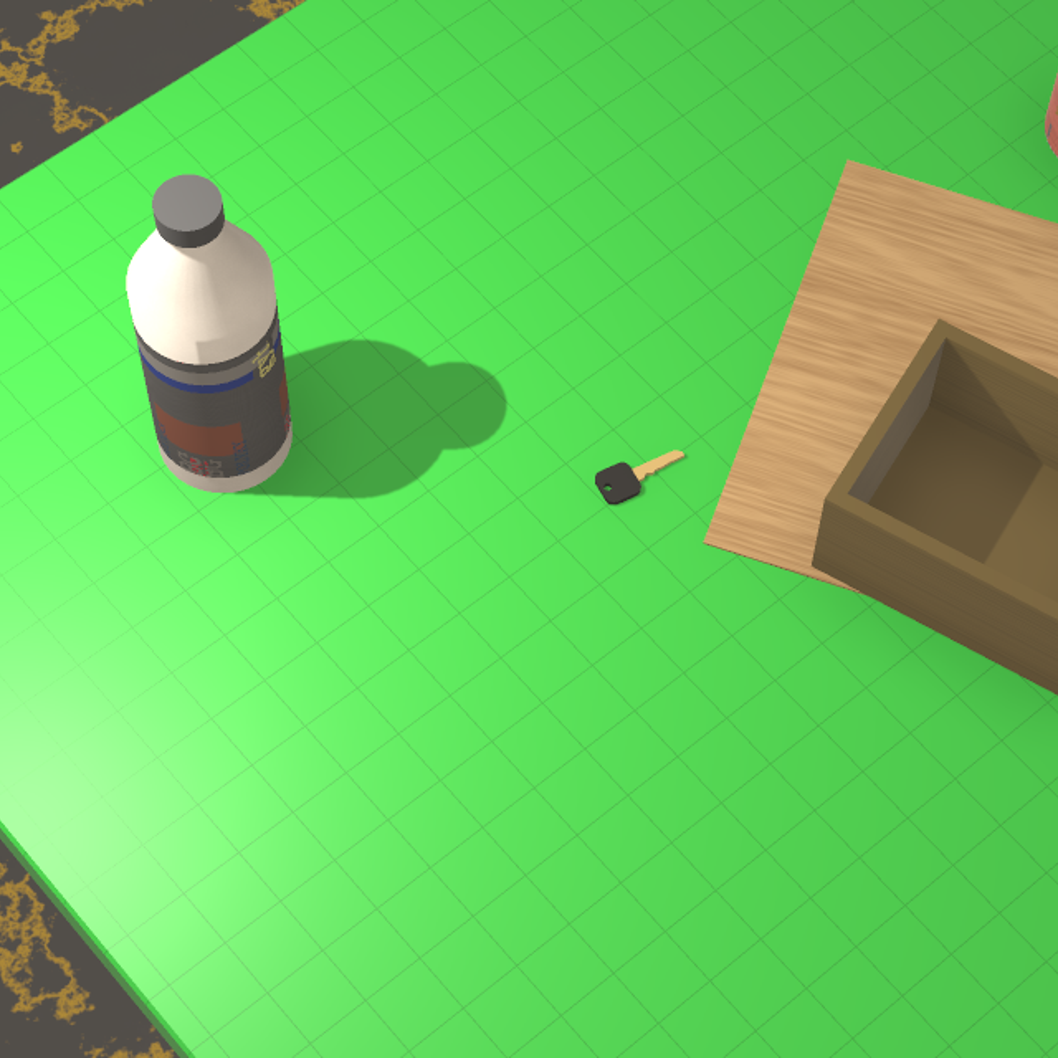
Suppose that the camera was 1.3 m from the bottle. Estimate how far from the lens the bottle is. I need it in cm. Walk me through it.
Depth ≈ 130.0 cm (your figure)
No estimate is needed, so the answer is 130.0 cm.
